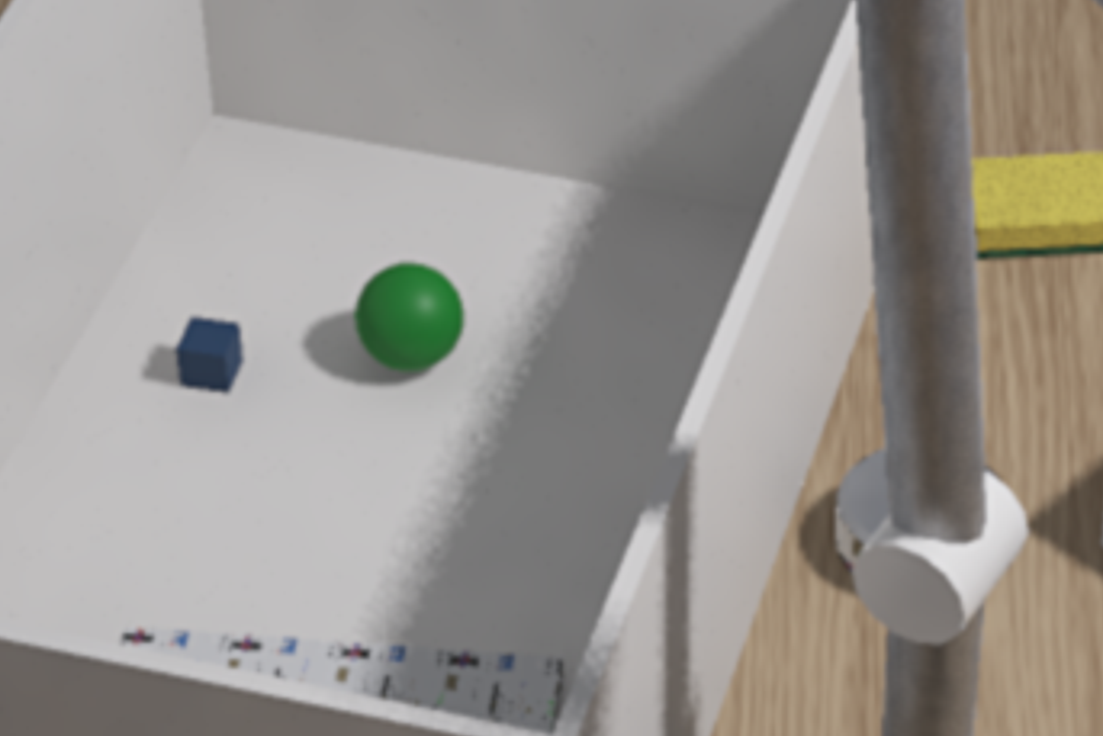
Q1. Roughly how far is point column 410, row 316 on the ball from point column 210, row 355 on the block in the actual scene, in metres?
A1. Roughly 0.1 m

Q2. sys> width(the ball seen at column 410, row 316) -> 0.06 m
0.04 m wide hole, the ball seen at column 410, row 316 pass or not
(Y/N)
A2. N

